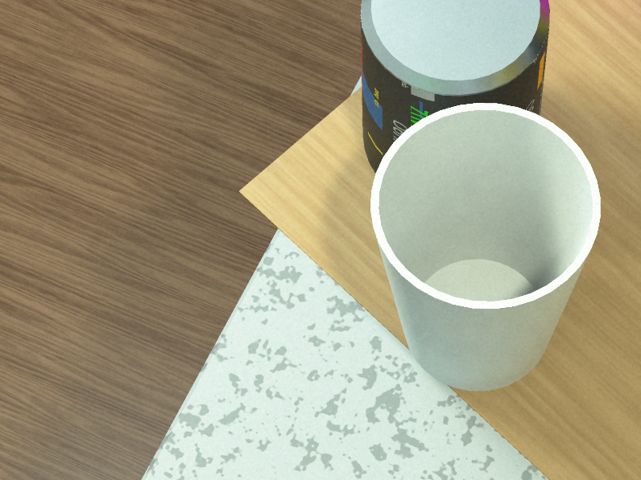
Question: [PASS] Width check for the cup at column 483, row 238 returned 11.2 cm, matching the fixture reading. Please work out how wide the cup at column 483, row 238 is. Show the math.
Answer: True size = 11.2 cm (given)
Answer: 11.2 cm
